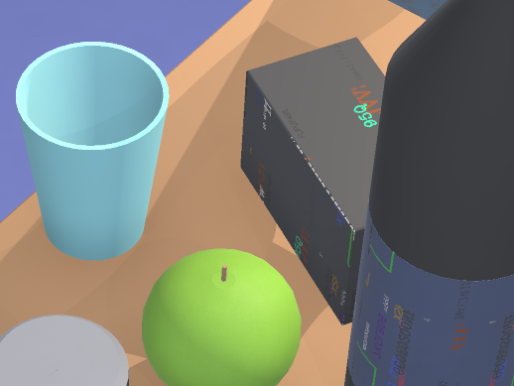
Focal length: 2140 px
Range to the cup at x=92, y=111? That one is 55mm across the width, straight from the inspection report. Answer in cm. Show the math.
True size = 5.5 cm, as given
Opposite edges: (24, 137), (155, 162)
Size in the image = sqrt((155 - 24)^2 + (162 - 137)^2) = 133 px
Distance from the camera = focal length * true size / size in the image = 2140 * 5.5 / 133 = 88.5 cm
